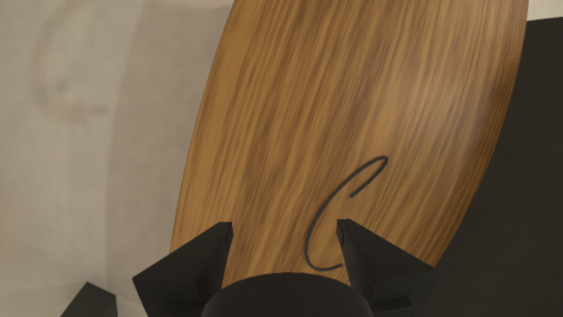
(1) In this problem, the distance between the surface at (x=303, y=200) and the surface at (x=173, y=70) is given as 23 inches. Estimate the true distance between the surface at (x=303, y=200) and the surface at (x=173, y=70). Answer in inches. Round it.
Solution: 23 inches
